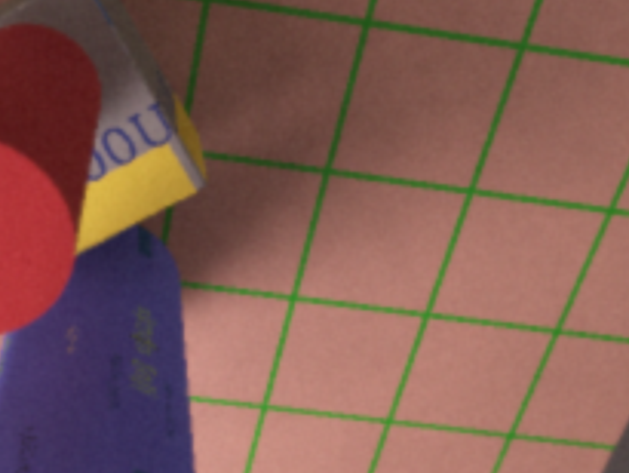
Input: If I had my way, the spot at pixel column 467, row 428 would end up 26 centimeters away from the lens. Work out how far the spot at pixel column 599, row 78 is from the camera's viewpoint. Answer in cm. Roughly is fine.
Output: 25
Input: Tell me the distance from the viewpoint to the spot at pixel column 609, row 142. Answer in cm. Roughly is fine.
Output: 26
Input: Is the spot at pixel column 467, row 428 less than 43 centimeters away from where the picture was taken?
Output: yes
